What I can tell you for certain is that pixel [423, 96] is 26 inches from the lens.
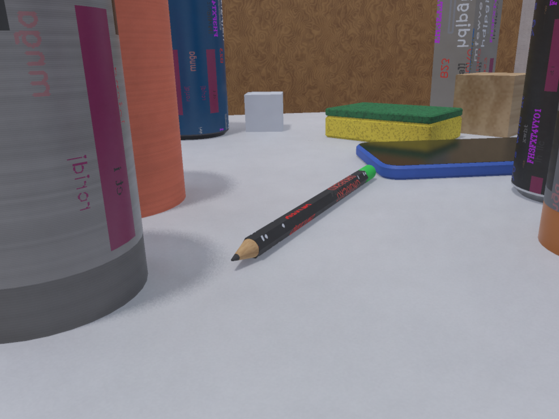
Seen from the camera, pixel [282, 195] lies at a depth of 7.3 inches.
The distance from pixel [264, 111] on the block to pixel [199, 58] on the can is 2.3 inches.
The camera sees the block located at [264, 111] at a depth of 13.1 inches.
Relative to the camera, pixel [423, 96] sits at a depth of 26 inches.
